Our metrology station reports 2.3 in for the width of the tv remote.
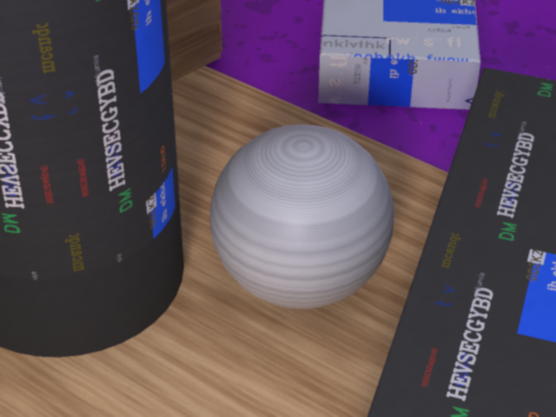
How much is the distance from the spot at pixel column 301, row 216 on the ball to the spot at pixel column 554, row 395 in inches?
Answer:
4.1 in.
